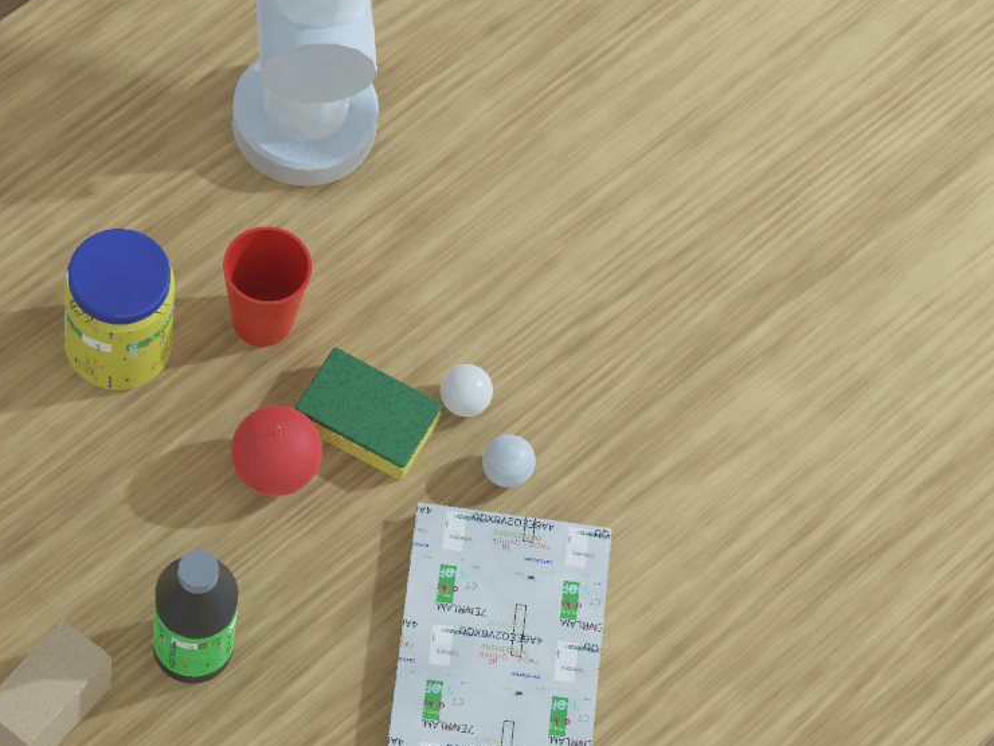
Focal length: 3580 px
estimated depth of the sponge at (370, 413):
9 ft
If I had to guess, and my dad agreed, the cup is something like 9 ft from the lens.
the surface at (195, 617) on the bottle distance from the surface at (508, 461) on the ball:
1 ft
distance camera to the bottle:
9 ft
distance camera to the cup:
10 ft
